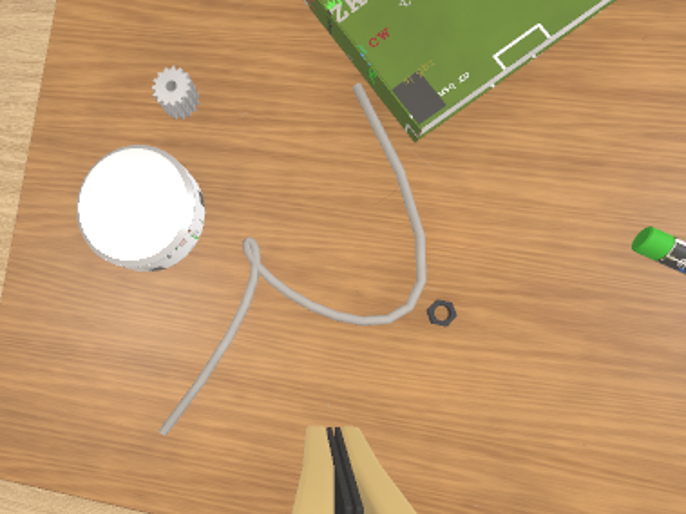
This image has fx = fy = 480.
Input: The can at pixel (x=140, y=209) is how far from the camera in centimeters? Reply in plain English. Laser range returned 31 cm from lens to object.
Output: The can at pixel (x=140, y=209) has a depth from the camera of 31 cm.
